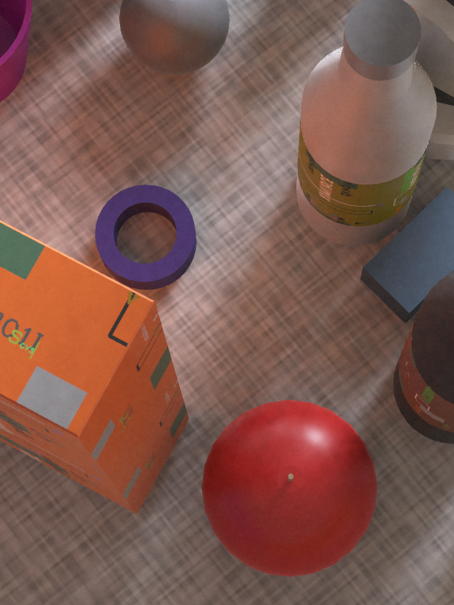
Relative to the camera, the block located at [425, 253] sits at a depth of 88 centimetres.
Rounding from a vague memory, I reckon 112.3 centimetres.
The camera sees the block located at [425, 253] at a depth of 88 centimetres.
